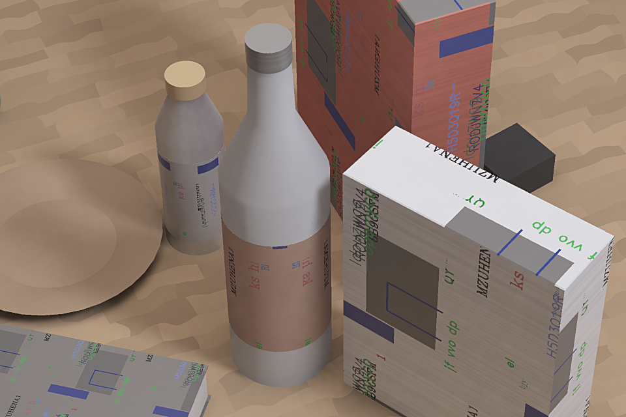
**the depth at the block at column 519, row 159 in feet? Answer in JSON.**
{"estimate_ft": 4.7}

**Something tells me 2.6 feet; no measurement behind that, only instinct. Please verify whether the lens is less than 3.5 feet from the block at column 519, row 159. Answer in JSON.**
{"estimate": false}

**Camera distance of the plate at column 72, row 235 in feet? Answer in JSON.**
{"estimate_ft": 4.6}

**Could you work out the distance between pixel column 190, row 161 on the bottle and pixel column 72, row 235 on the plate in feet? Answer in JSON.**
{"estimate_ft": 0.5}

